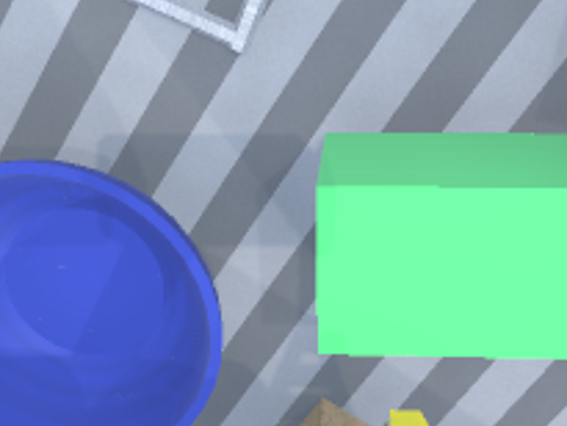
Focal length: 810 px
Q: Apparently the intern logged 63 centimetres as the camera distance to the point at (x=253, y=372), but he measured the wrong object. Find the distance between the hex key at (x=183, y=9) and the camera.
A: Relative to the camera, the hex key at (x=183, y=9) sits at a depth of 20.2 centimetres.
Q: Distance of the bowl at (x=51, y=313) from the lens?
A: The bowl at (x=51, y=313) sits 23.5 centimetres from the camera.
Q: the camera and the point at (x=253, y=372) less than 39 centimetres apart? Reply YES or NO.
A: YES
